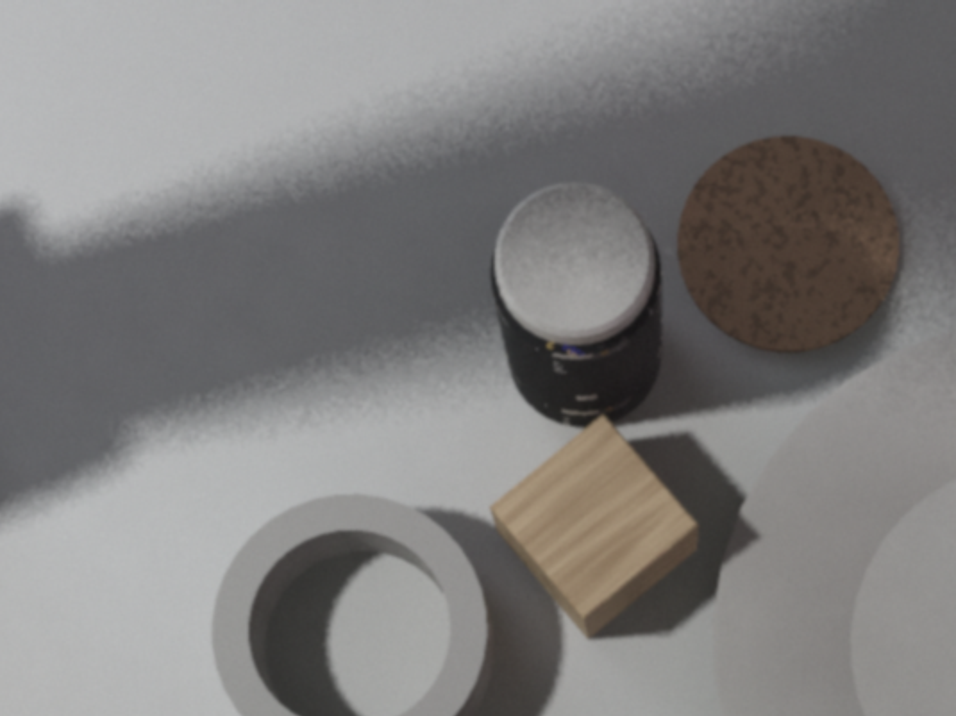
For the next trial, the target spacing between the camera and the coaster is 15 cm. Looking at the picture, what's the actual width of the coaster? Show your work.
Depth: about 121.3 cm
Opposite edges: (678, 244), (897, 244)
Size in pixels = 897 - 678 = 219 px
Focal length: about 3050 px
Real size = depth * size in pixels / focal length = 121.3 * 219 / 3050 = 8.7 cm
